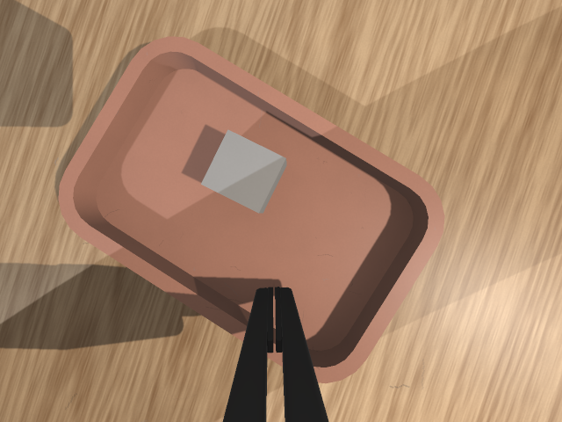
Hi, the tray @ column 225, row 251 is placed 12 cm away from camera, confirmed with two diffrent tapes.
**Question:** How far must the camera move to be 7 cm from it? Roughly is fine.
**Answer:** 5 cm

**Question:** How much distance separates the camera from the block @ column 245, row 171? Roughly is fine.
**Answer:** 10 cm

